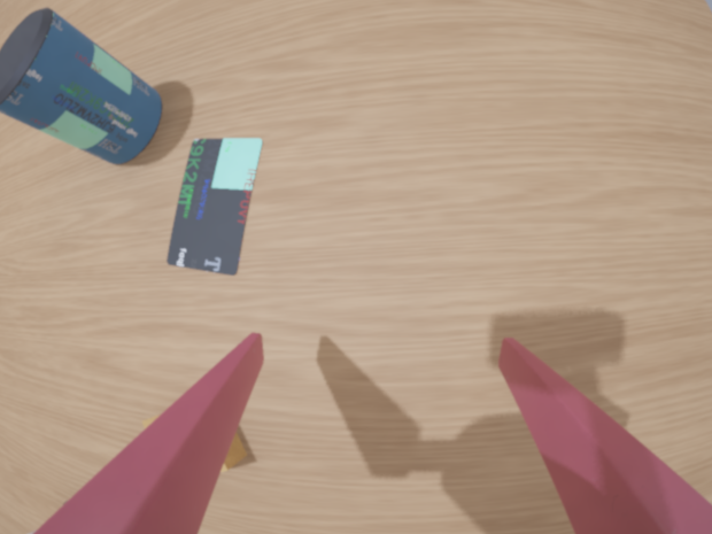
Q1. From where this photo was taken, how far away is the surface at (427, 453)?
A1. 185 mm

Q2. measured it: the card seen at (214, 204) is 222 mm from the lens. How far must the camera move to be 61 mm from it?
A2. 161 mm

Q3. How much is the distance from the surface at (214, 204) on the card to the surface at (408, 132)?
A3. 126 mm

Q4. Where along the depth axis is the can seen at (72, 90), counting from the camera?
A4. 155 mm

